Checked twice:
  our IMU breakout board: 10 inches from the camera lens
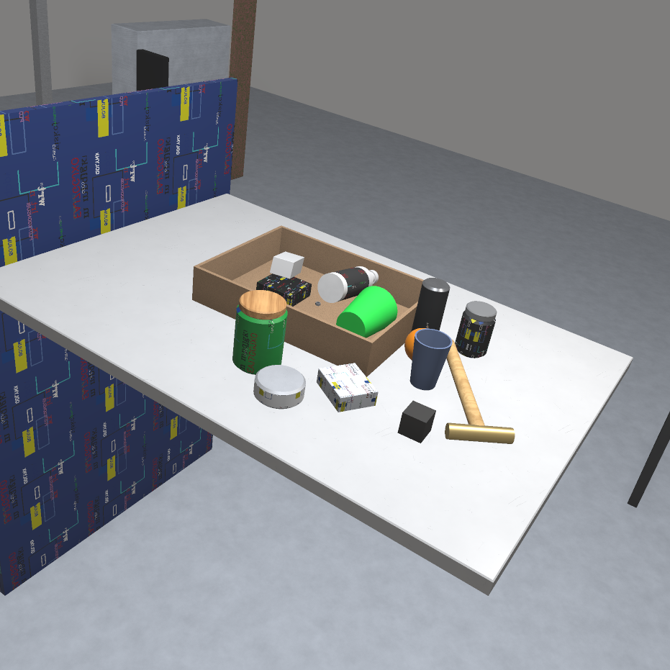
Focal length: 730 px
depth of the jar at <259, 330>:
47.8 inches.
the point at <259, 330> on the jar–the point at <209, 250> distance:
20.1 inches.
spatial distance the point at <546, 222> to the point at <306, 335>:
151 inches.
